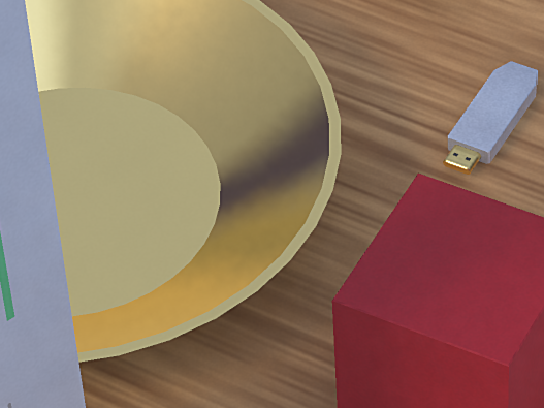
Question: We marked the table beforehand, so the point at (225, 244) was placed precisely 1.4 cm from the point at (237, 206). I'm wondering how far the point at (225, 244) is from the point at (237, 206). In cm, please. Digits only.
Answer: 1.4

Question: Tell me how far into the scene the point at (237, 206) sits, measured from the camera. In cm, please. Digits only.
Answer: 73

